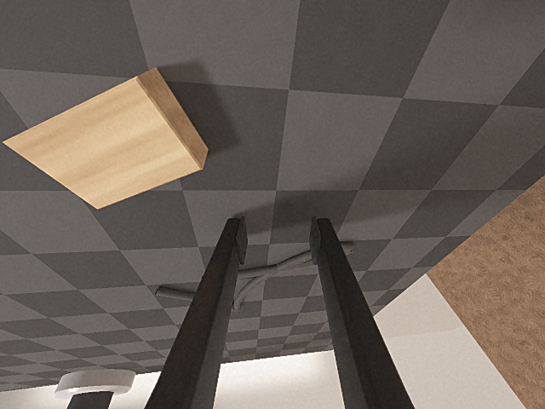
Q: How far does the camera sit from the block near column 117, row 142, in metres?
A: 0.053 meters.
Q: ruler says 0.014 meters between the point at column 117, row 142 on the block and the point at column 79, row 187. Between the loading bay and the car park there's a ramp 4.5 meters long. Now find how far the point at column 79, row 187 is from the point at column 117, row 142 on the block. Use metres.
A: 0.014 meters.
